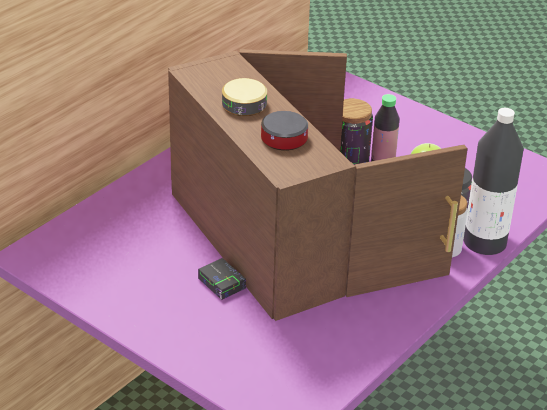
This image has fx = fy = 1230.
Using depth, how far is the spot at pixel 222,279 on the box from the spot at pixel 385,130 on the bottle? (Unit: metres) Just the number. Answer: 0.53
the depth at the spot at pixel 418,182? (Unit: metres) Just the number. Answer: 2.23
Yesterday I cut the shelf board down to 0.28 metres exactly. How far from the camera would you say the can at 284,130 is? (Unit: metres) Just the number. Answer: 2.19
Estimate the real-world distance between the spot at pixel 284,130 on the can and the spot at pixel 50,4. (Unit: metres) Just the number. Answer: 0.52
